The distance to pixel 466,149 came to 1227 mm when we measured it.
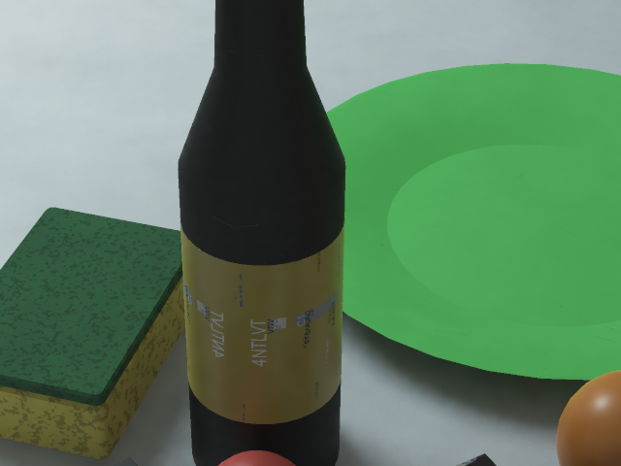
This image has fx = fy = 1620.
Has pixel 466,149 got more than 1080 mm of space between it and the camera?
Yes.
